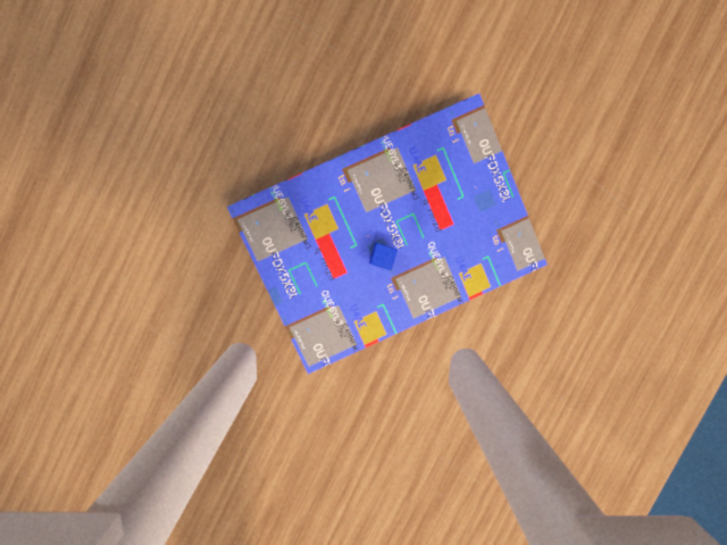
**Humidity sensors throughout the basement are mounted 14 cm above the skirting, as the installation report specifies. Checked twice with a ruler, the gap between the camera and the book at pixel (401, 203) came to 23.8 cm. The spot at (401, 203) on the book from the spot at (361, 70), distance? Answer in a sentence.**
A straight line from the spot at (401, 203) on the book to the spot at (361, 70) would be 12 cm long.

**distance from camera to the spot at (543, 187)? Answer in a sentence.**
The camera sees the spot at (543, 187) at a depth of 26.6 cm.

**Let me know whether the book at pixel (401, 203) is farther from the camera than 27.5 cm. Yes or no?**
No

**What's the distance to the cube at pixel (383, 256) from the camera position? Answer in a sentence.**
The distance between the lens and the cube at pixel (383, 256) is 22.4 cm.

